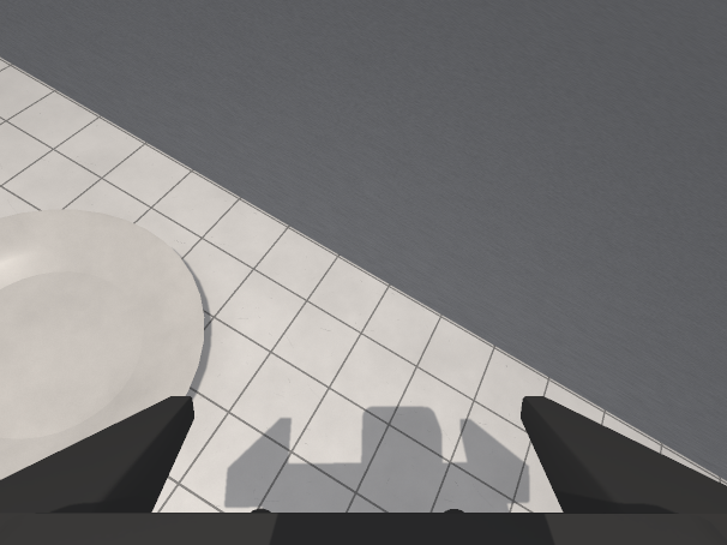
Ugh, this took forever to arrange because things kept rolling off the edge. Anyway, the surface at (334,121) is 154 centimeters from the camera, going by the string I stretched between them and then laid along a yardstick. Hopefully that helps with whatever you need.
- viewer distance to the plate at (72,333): 33.9 centimeters.
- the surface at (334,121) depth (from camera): 154 centimeters.
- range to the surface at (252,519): 7.1 centimeters.
